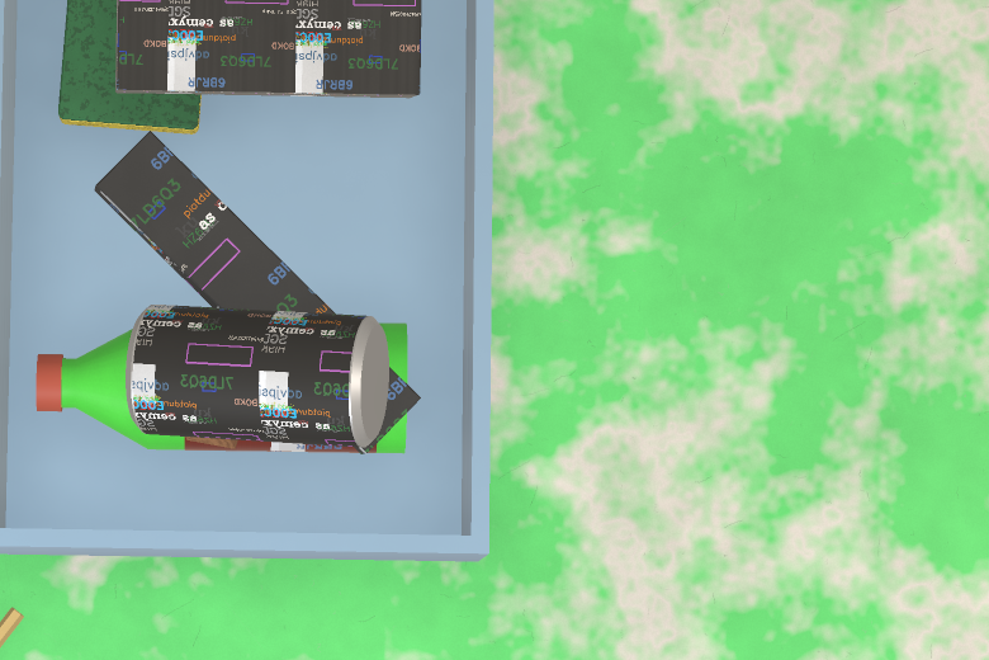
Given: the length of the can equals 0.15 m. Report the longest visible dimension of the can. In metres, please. It's 0.15 m long.
